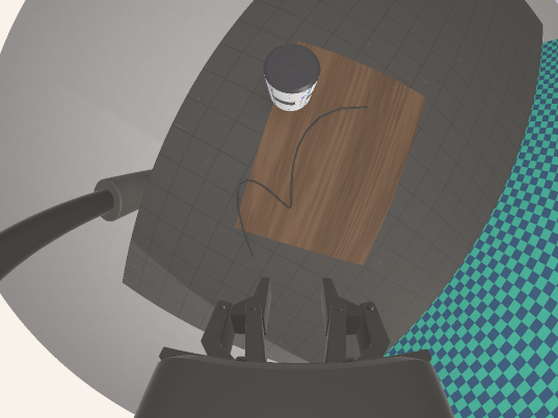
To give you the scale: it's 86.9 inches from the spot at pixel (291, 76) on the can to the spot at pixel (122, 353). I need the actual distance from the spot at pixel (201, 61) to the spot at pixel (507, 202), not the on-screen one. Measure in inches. 46.9 inches
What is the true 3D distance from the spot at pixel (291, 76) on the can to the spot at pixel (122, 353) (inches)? 86.9 inches
